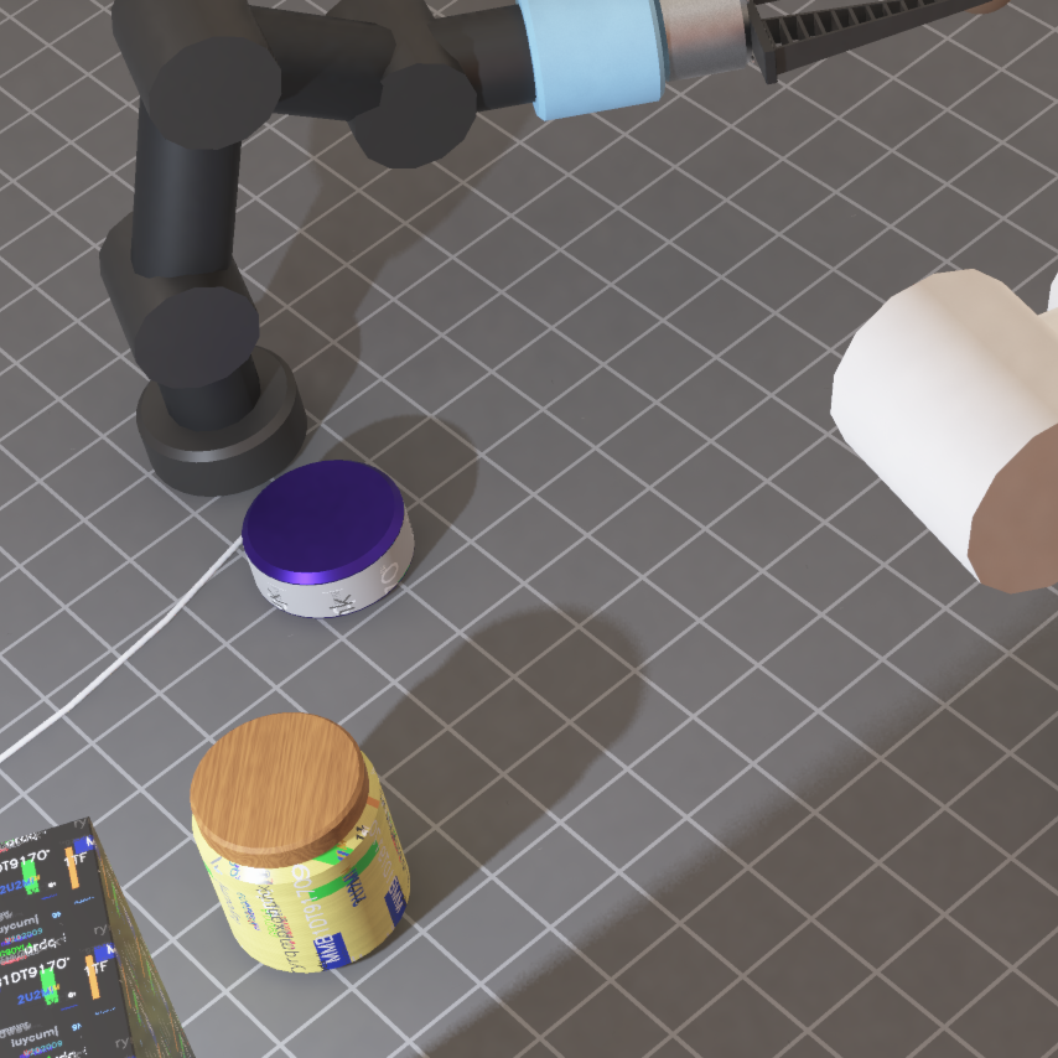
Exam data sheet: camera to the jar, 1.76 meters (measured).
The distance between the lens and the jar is 1.76 meters.
